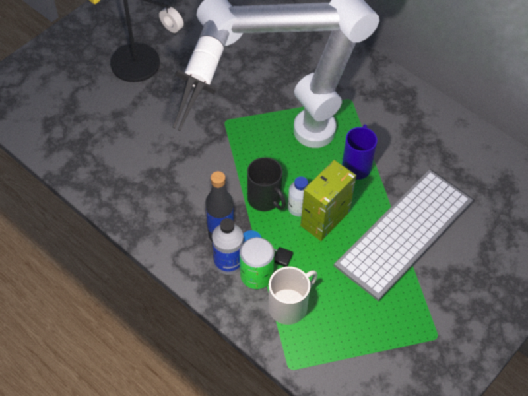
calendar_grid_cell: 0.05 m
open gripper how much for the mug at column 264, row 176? 0.08 m
